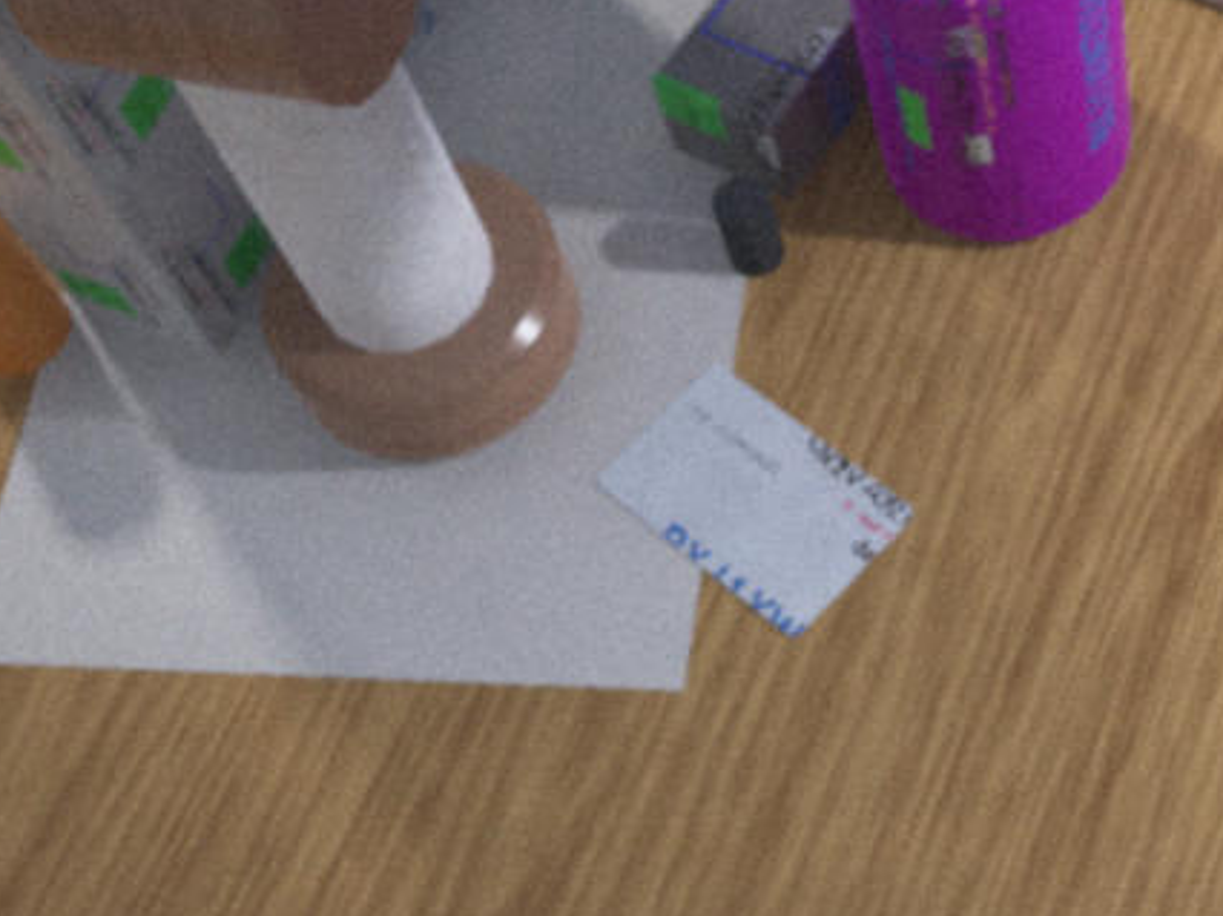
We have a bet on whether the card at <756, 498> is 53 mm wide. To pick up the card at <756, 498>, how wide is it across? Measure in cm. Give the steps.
Distance from the camera ~ 70.5 cm
Edges: (702, 563), (807, 430)
Size in pixels = sqrt((807 - 702)**2 + (563 - 430)**2) = 169 px
Focal length ~ 2340 px
Physical size = distance from the camera * size in pixels / focal length = 70.5 * 169 / 2340 = 5.1 cm
